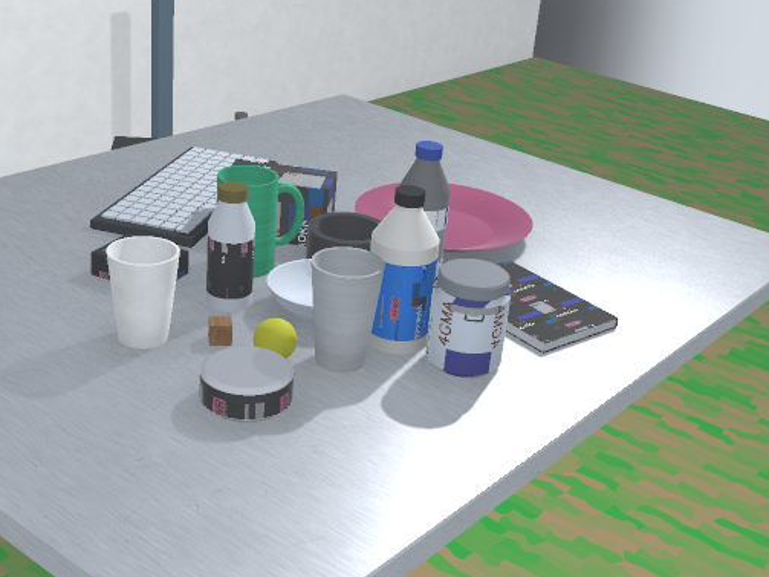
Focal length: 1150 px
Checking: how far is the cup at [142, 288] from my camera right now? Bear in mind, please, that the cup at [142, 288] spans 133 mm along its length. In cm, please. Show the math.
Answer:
True span = 13.3 cm (given)
Edge pixels: (143, 236), (143, 348)
Span in pixels = 348 - 236 = 112 px
Depth = focal length * true span / span in pixels = 1150 * 13.3 / 112 = 136.6 cm
